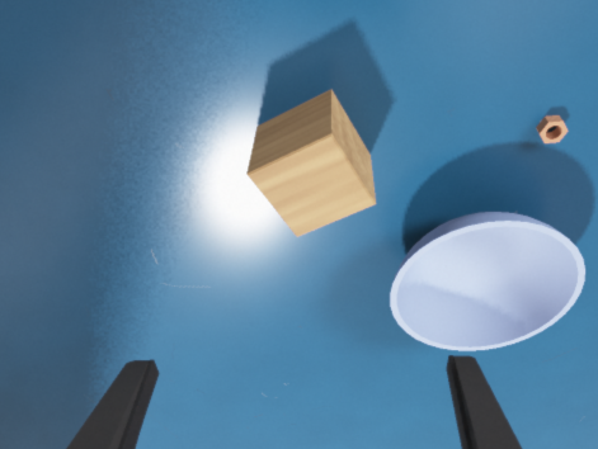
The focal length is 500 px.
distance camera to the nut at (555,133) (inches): 7.5
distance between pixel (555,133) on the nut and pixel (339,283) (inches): 4.9
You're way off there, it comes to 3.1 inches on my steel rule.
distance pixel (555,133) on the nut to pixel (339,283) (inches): 3.1
